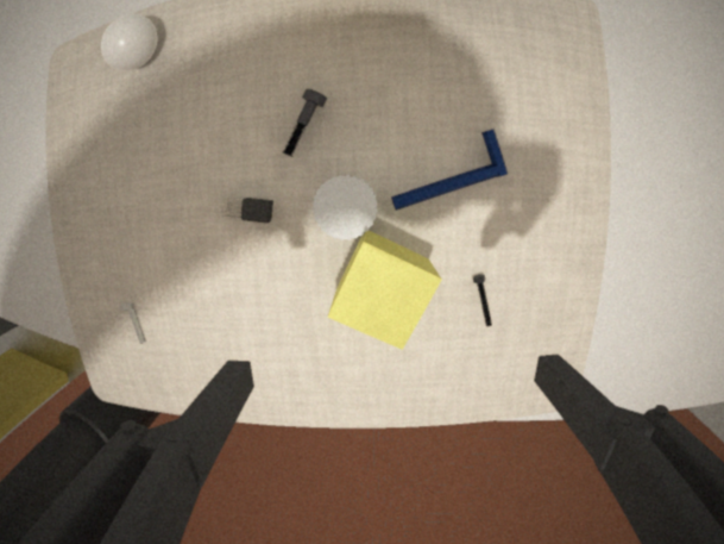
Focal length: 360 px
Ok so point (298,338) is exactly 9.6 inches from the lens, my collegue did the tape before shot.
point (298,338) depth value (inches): 9.6
